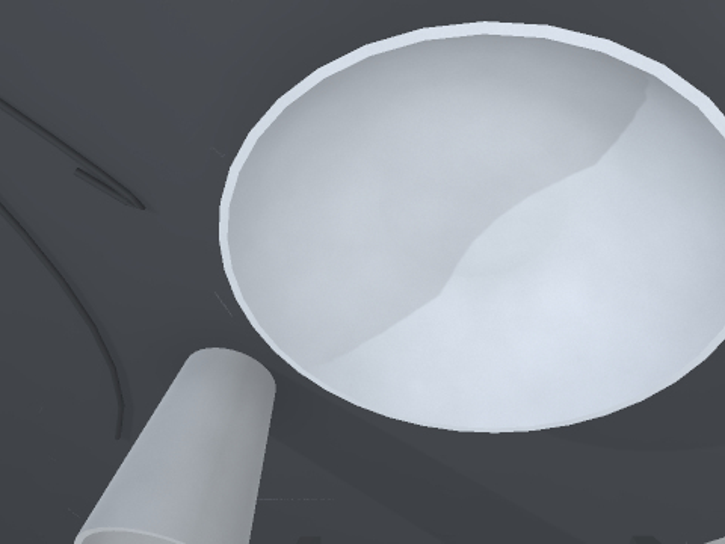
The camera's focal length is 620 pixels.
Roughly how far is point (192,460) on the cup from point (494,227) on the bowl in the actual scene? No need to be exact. 16 cm
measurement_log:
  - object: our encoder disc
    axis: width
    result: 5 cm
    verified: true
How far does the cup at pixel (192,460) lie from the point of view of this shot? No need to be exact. 26 cm
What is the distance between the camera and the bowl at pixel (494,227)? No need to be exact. 24 cm
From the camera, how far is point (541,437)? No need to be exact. 33 cm
